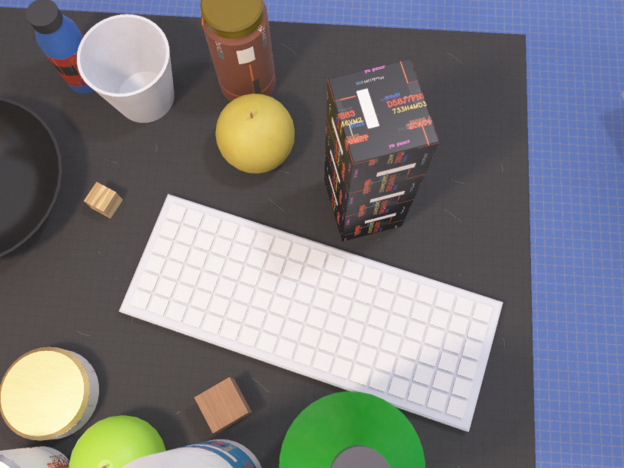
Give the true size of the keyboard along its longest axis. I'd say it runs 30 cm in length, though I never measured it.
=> approx. 35.5 cm
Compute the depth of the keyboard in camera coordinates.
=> approx. 62.3 cm
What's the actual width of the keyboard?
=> approx. 12.8 cm
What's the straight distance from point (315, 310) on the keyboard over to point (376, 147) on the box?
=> approx. 21.8 cm
